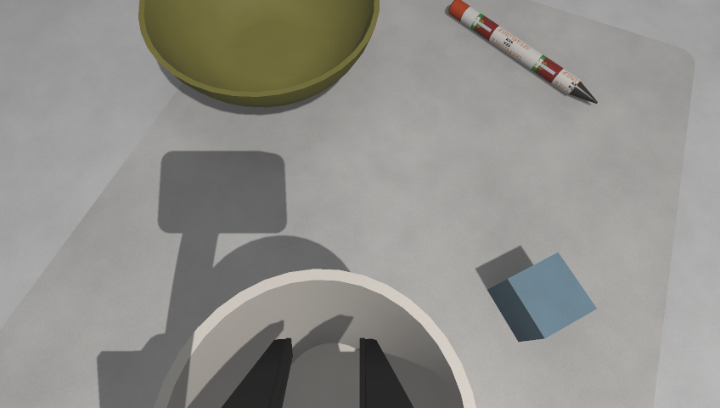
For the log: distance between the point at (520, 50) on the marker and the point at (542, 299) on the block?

16.5cm.

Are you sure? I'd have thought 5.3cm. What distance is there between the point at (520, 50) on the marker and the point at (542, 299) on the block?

16.5cm.

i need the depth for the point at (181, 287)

20.4cm.

